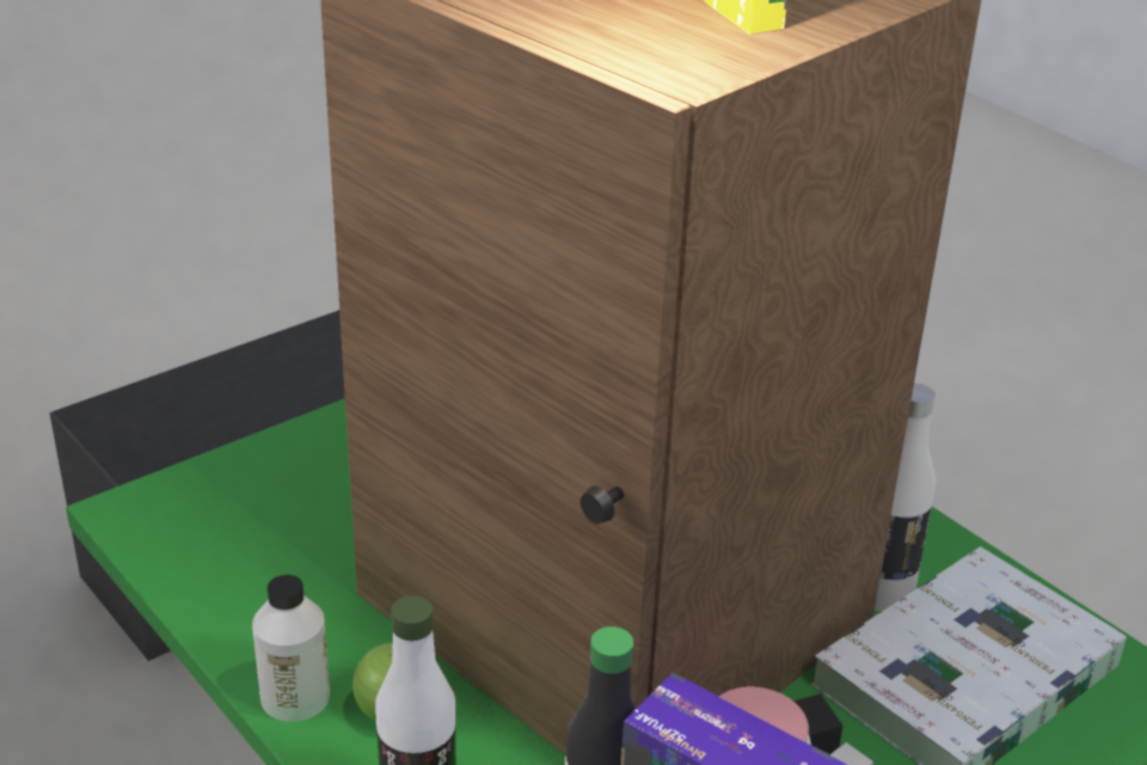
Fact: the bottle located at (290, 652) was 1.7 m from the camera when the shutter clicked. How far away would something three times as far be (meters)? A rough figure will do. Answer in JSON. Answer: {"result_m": 5.1}
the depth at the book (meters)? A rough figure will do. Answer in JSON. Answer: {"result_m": 1.8}
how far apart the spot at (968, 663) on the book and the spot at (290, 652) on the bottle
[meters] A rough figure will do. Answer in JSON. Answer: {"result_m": 0.7}
